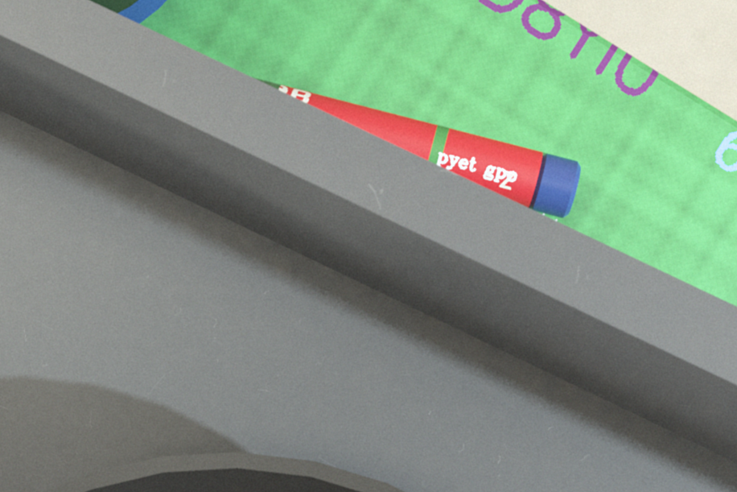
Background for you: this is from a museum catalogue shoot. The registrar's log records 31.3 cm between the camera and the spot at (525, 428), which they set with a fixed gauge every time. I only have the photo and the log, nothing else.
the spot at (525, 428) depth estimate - 31.3 cm
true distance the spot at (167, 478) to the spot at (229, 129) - 7.8 cm
